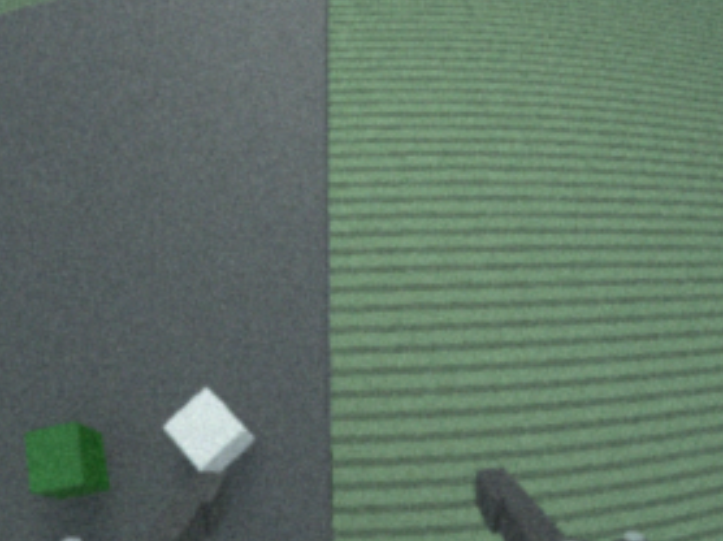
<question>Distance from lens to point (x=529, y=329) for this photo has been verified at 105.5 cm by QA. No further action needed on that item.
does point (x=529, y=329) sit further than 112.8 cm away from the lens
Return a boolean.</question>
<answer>false</answer>
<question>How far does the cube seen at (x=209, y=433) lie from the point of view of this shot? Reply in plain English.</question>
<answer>That's 21.7 cm.</answer>
